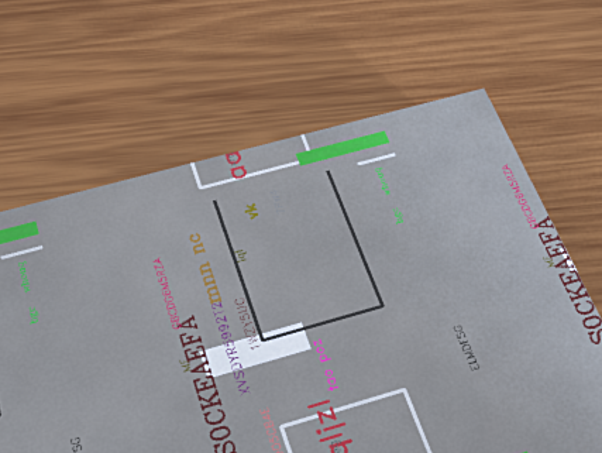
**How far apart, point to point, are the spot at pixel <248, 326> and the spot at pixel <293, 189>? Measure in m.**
0.04 m

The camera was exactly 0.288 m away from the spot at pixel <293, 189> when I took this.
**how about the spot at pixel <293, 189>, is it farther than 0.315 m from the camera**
no

